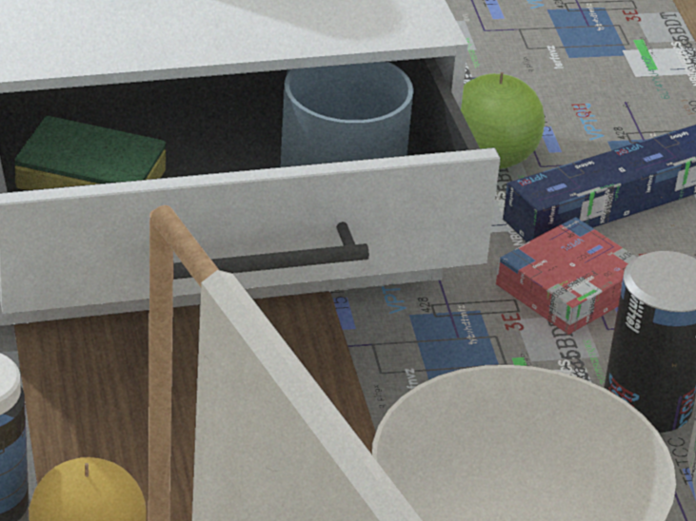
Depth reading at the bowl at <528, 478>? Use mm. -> 1509
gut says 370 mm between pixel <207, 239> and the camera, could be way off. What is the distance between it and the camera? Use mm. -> 1461
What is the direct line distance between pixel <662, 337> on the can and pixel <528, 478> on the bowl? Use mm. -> 134
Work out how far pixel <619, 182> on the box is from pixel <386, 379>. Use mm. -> 285
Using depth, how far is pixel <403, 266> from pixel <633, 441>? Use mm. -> 199
